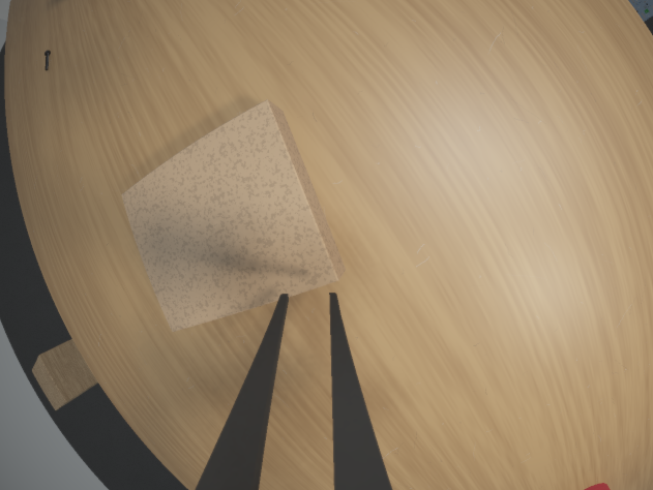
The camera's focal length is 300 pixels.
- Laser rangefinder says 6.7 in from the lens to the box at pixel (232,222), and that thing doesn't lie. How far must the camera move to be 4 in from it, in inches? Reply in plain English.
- It works out to 2.7 in.
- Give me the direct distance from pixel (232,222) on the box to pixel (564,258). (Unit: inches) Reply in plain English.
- 8.6 in
